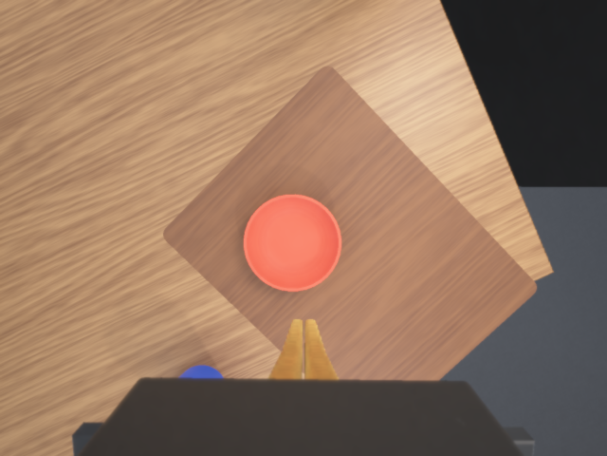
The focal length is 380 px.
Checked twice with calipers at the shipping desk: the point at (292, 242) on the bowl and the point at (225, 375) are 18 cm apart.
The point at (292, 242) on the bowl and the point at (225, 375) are 18 cm apart.
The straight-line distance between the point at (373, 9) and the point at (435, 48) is 8 cm.
